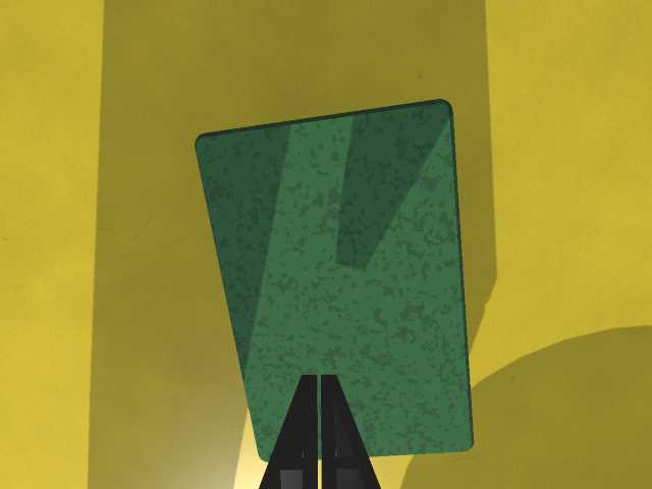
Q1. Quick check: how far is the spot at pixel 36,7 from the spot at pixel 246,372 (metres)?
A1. around 0.119 meters

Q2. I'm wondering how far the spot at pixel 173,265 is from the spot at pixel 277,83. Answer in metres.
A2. around 0.066 meters

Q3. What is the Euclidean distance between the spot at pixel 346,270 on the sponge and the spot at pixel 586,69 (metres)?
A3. around 0.084 meters

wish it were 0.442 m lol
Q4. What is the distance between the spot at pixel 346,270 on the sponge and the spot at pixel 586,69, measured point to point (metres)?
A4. around 0.084 meters

